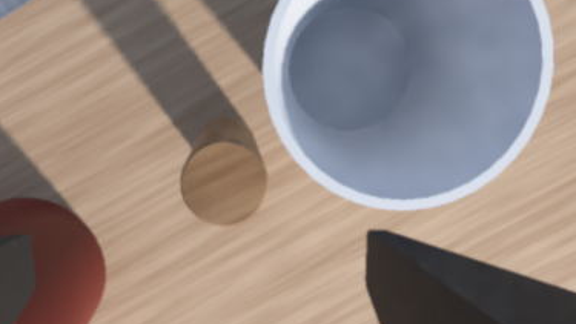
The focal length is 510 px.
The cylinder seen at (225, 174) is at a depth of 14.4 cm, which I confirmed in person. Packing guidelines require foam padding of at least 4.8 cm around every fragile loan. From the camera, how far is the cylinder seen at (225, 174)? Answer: 14.4 cm
